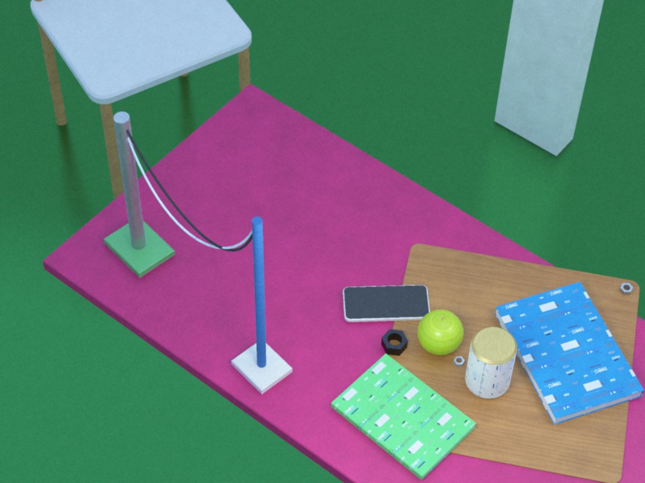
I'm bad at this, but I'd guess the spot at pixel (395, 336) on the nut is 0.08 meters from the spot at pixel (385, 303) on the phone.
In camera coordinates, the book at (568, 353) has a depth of 2.44 meters.
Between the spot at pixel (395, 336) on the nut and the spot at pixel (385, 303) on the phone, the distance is 0.07 meters.
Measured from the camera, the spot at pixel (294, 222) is 2.63 meters away.
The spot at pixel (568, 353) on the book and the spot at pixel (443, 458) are 0.29 meters apart.
